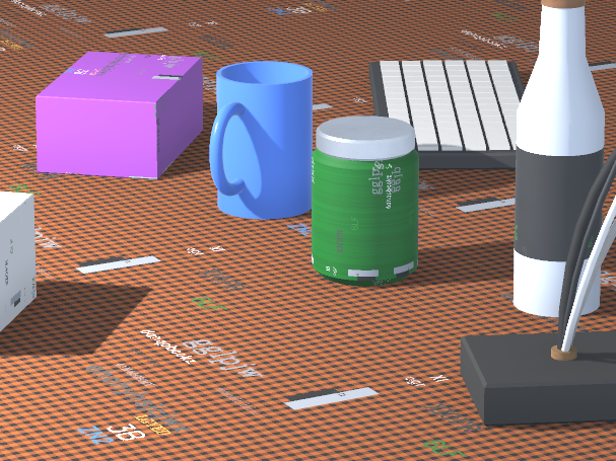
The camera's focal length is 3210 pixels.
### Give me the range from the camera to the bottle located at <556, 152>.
217 cm

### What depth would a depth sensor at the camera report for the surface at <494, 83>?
275 cm

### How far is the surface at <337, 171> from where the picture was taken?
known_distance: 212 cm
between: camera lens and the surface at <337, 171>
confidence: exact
212 cm

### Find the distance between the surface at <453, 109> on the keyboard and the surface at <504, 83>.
9 cm

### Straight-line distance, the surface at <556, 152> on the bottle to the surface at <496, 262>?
16 cm

